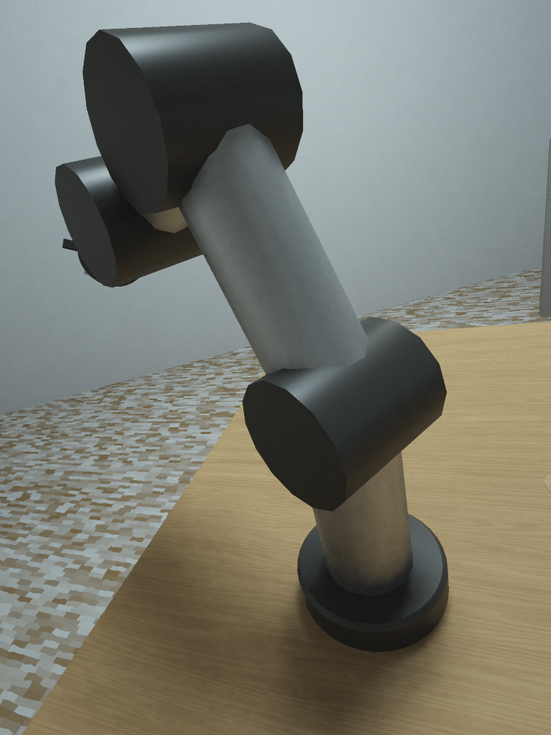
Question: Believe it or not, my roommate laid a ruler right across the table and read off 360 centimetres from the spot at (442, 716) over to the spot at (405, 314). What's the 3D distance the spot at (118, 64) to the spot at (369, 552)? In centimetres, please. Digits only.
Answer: 41.9

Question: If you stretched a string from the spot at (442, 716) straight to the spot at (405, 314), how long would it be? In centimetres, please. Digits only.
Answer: 360

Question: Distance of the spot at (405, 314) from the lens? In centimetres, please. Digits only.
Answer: 373.4

